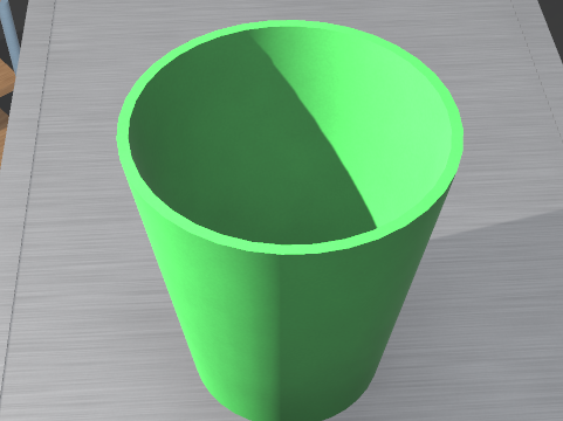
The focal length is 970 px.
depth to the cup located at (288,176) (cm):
31.4
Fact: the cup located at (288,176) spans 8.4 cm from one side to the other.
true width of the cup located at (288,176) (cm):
8.4
